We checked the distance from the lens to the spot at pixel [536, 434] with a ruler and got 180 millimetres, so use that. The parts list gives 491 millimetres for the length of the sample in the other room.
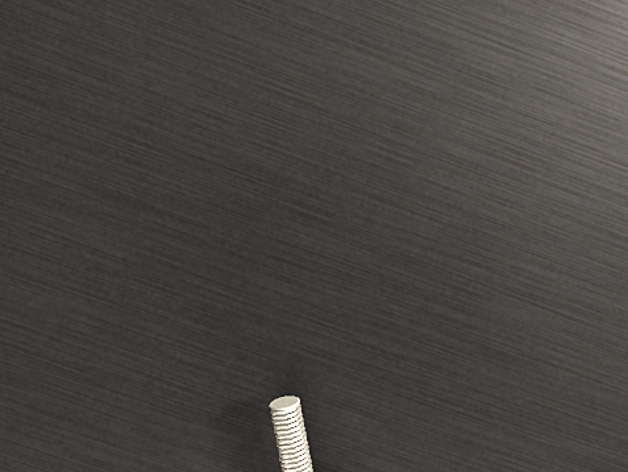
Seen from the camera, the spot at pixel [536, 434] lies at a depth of 180 millimetres.
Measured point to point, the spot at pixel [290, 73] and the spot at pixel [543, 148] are 63 millimetres apart.
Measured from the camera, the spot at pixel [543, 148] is 168 millimetres away.
